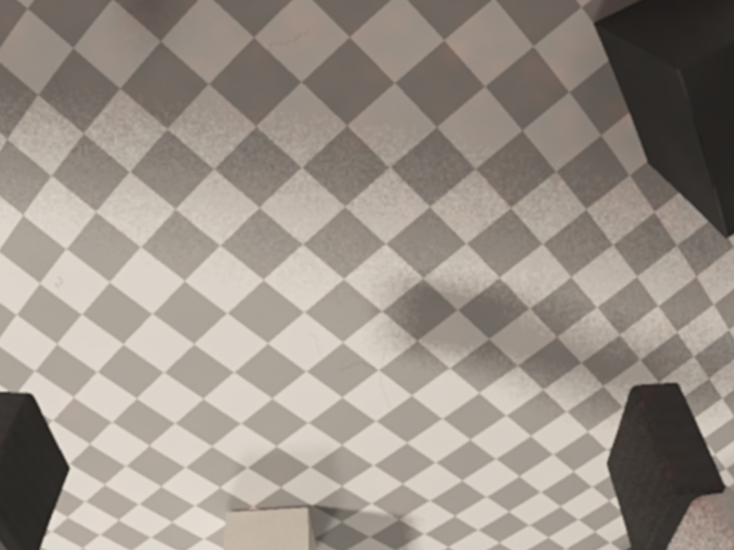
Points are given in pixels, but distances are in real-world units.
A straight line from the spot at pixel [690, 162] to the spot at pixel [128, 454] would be 16.1 centimetres long.
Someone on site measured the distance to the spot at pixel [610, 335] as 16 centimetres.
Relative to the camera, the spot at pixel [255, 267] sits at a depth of 14.2 centimetres.
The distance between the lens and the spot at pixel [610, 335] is 16 centimetres.
